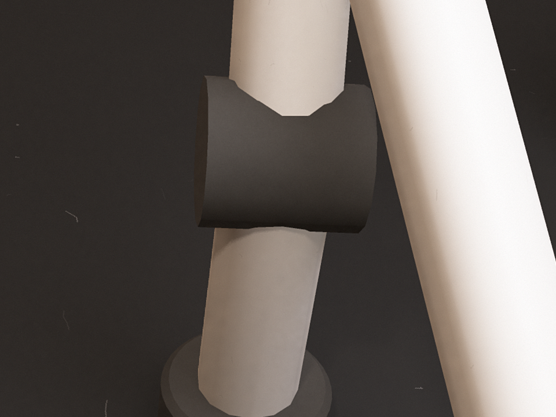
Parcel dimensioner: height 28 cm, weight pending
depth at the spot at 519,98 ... 105.3 cm
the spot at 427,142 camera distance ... 52.9 cm
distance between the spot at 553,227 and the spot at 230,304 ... 33.5 cm
